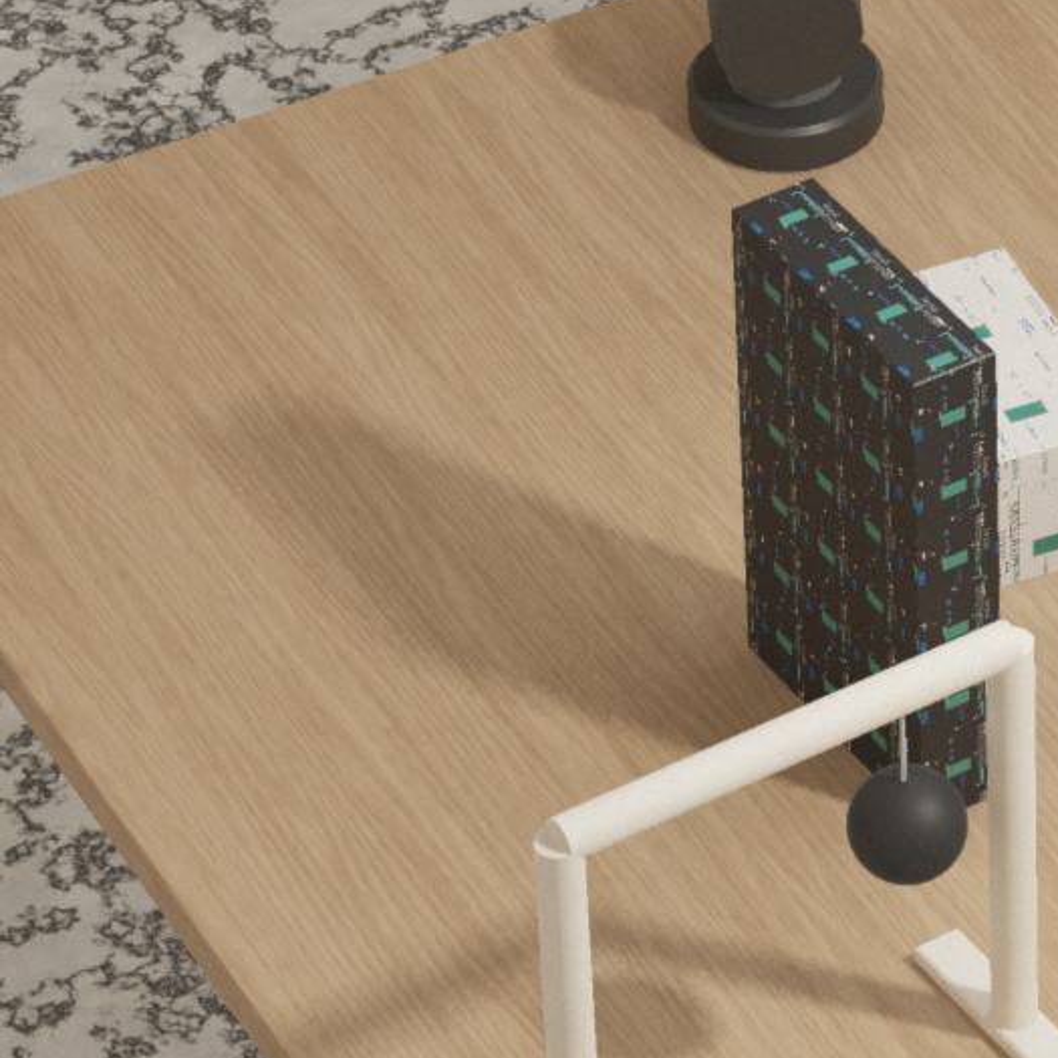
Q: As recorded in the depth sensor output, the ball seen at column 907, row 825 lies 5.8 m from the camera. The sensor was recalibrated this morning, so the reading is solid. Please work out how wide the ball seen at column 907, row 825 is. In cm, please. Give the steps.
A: Distance from the camera = 580.0 cm (given)
Edges: (847, 825), (966, 825)
Apparent size = 966 - 847 = 119 px
Focal length: about 8230 px
Actual size = distance from the camera * apparent size / focal length = 580.0 * 119 / 8230 = 8.4 cm
